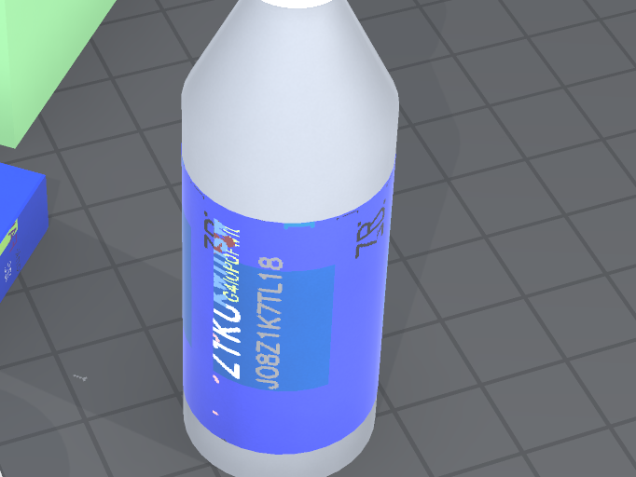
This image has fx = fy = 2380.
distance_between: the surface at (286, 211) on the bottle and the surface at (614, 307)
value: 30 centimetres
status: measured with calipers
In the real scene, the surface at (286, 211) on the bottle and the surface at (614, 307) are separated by 30 centimetres, point to point.
